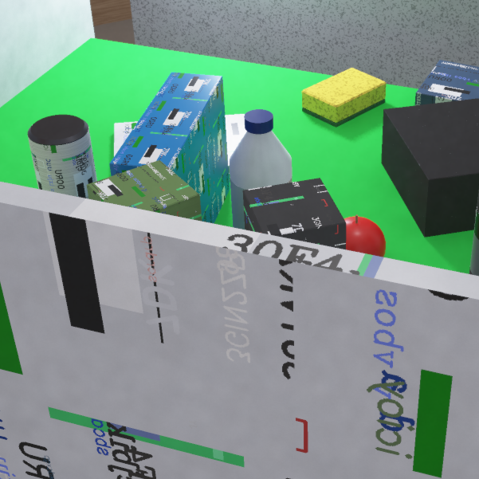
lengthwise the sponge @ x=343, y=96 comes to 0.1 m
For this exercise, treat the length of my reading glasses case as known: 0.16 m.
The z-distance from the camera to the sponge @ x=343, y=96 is 1.13 m.
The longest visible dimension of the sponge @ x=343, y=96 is 0.1 m.
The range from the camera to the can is 0.89 m.
